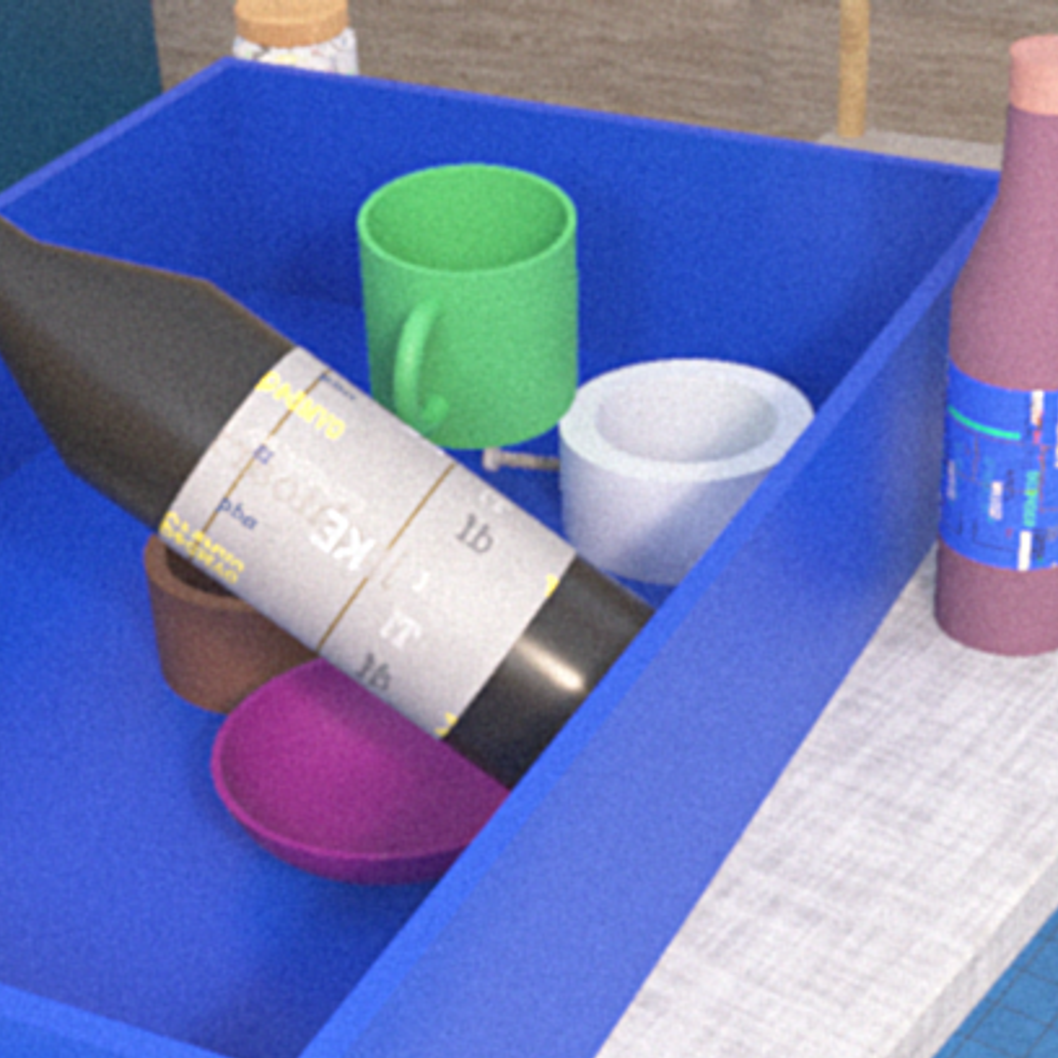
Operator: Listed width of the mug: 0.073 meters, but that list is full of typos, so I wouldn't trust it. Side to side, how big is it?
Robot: about 0.082 meters
